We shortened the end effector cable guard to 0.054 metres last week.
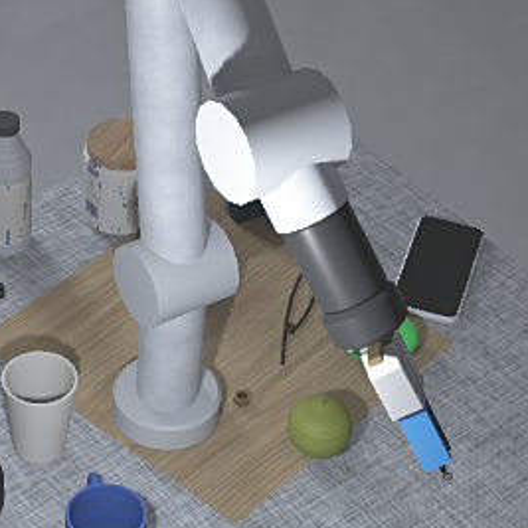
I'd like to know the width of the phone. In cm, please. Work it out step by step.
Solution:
Distance ~ 237.8 cm
Opposite edges: (406, 258), (470, 279)
Apparent span = sqrt((470 - 406)**2 + (279 - 258)**2) = 67 px
Focal length ~ 2130 px
True span = distance * apparent span / focal length = 237.8 * 67 / 2130 = 7.5 cm
